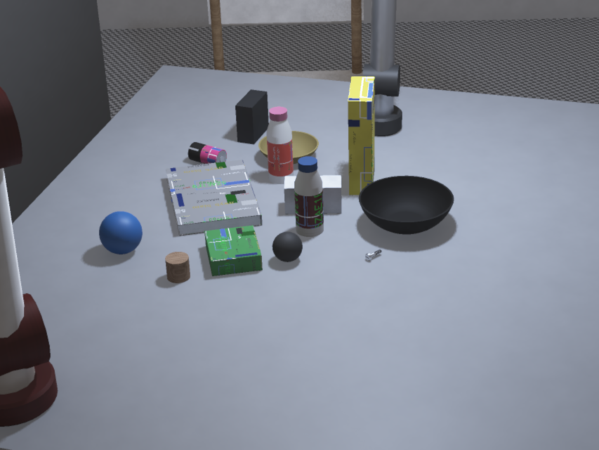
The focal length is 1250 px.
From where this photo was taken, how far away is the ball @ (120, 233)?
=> 6.2 feet
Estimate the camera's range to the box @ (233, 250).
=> 6.2 feet
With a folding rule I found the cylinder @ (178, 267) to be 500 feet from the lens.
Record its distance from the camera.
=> It looks closer to 6.1 feet, so I'd double-check that 500 feet.
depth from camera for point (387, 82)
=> 7.3 feet
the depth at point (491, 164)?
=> 7.1 feet
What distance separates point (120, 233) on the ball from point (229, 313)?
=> 0.8 feet
